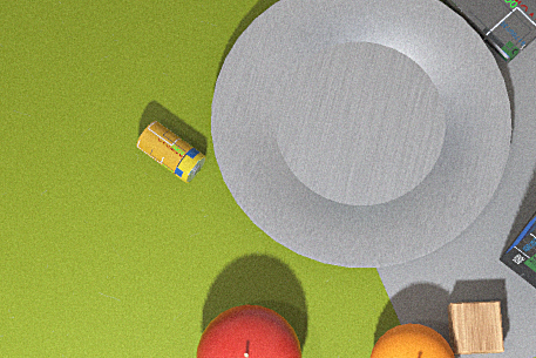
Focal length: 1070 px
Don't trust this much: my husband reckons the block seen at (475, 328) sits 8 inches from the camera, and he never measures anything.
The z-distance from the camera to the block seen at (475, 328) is 31 inches.
